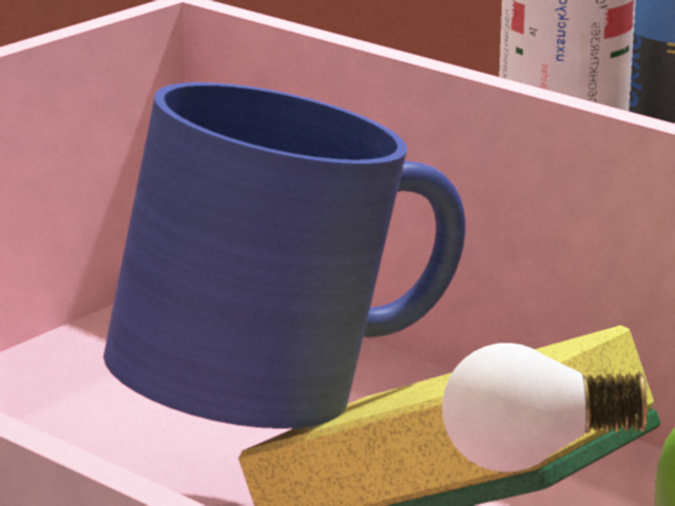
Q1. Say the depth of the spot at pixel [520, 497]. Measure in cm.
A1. 74.4 cm

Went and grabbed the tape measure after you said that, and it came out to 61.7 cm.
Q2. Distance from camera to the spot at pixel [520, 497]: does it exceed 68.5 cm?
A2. no

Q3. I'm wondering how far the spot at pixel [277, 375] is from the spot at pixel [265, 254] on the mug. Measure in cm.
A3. 3.3 cm

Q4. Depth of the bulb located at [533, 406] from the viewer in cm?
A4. 49.1 cm

